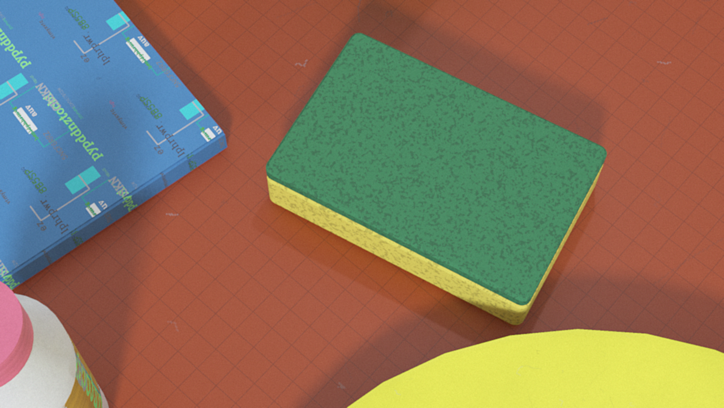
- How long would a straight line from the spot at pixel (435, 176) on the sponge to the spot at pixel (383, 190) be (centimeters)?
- 1.9 cm
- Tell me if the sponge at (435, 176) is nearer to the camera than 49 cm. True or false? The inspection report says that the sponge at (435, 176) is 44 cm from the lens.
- true
